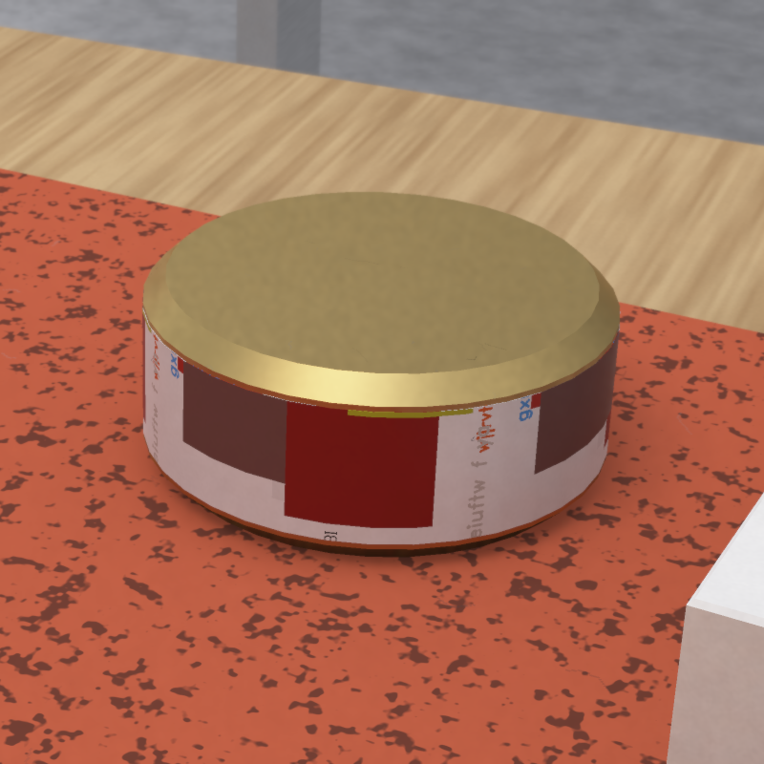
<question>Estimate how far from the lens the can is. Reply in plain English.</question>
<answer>Roughly 36.6 centimeters.</answer>
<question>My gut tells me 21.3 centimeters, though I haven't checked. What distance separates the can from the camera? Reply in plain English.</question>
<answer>Around 36.6 centimeters.</answer>
